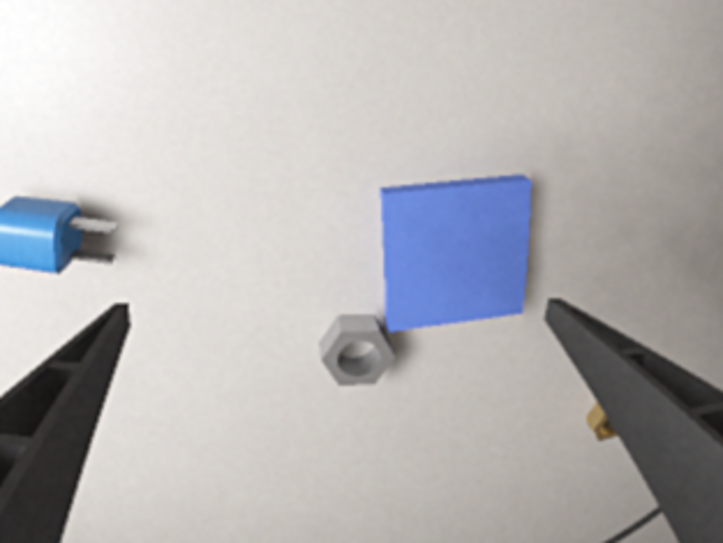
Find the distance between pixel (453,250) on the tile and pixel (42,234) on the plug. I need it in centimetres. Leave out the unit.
14.9
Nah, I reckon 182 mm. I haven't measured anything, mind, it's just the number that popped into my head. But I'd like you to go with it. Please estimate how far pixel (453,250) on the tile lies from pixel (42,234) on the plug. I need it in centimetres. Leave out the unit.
14.9
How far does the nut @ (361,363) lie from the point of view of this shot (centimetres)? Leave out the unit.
23.3
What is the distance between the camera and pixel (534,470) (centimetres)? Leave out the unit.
28.6
